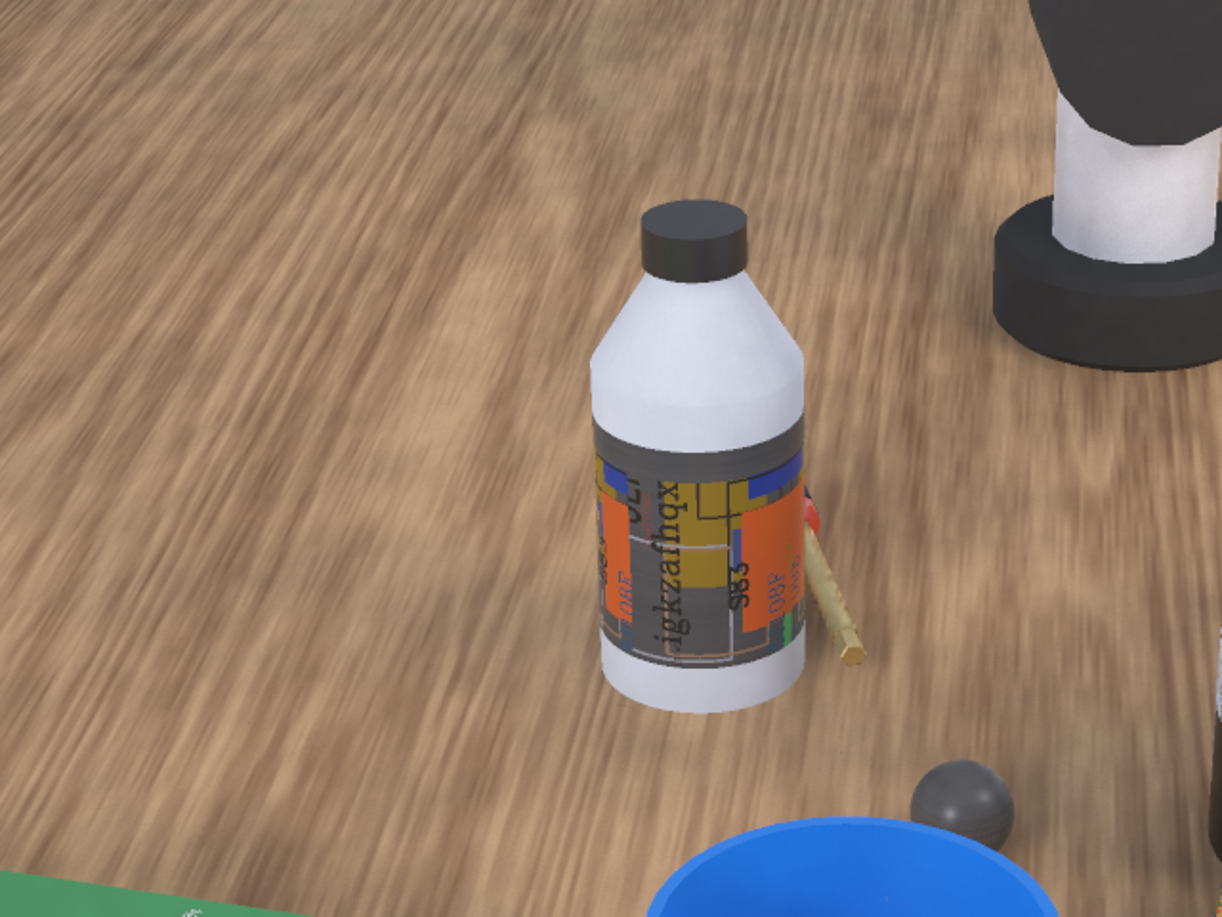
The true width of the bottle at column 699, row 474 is 2.3 inches.
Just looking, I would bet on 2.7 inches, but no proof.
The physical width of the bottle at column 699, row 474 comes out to 2.3 inches.
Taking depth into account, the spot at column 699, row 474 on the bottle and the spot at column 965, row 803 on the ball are 4.8 inches apart.
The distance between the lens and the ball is 30.5 inches.
